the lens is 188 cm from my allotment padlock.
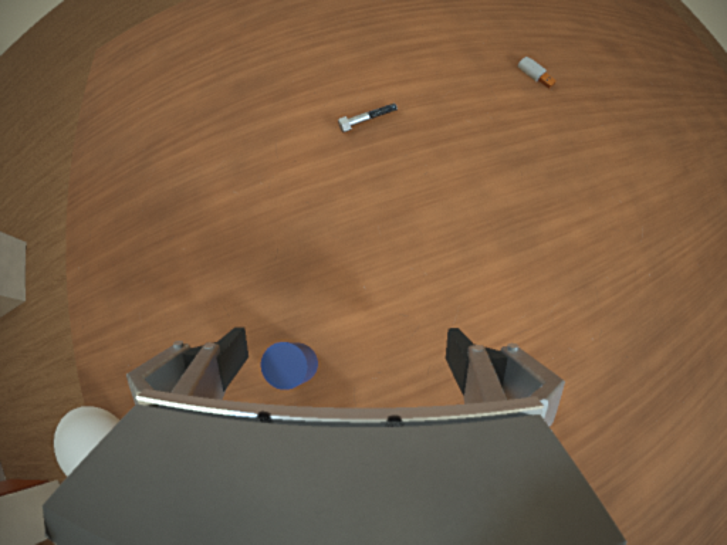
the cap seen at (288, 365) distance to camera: 15 cm
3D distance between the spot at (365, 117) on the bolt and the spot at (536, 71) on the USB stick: 15 cm
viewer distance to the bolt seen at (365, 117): 21 cm
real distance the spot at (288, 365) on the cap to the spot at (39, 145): 234 cm
